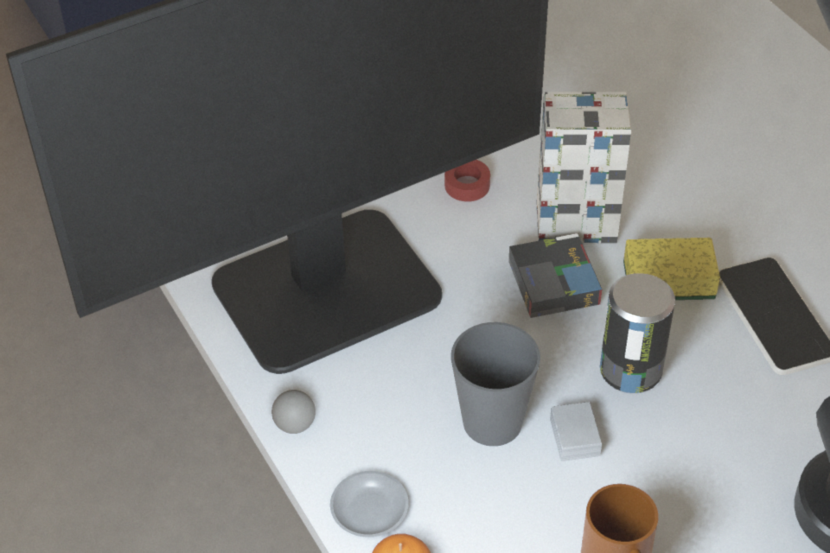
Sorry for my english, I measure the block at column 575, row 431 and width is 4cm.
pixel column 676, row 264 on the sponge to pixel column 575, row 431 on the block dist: 22cm
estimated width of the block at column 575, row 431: 4cm
